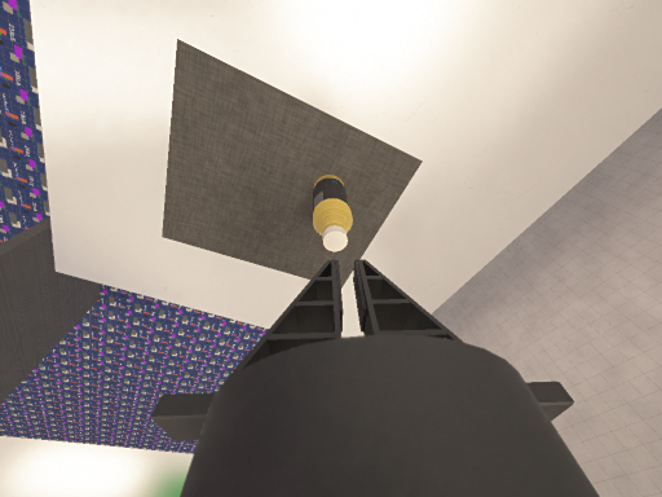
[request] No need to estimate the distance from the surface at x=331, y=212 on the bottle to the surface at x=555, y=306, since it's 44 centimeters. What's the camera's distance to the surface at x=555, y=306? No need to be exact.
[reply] 43 centimeters.
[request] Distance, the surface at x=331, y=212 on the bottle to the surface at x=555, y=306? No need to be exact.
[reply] 44 centimeters.
